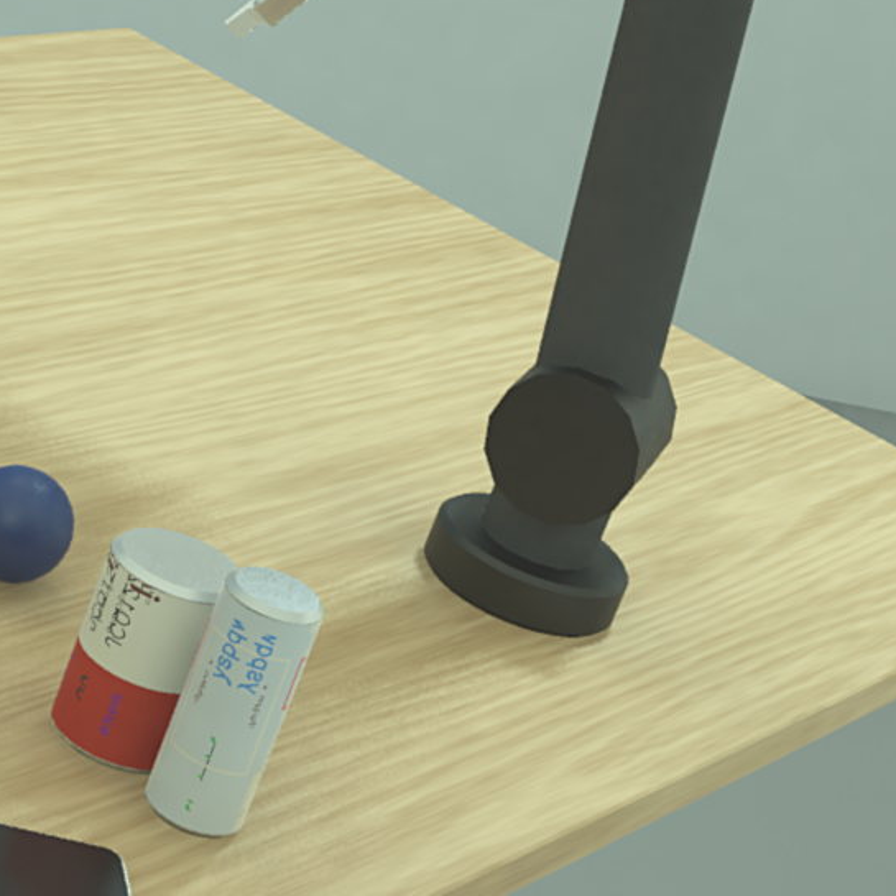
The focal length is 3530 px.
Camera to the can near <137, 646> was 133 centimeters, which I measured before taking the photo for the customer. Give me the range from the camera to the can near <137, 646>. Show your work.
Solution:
Depth = 133.0 cm, as given
There's nothing to calculate: the depth is 133.0 cm.
